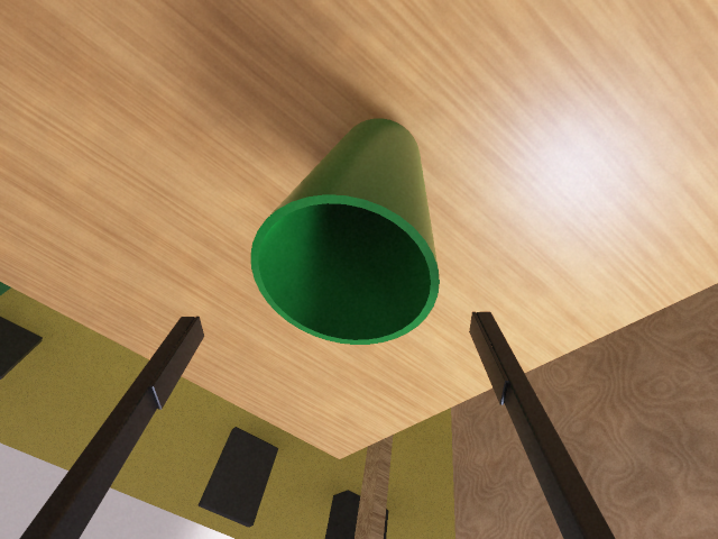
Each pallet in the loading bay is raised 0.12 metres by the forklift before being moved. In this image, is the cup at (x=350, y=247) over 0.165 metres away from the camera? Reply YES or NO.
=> YES
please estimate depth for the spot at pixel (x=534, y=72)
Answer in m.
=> Around 0.182 metres
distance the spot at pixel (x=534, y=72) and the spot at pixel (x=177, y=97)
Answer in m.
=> Around 0.194 metres
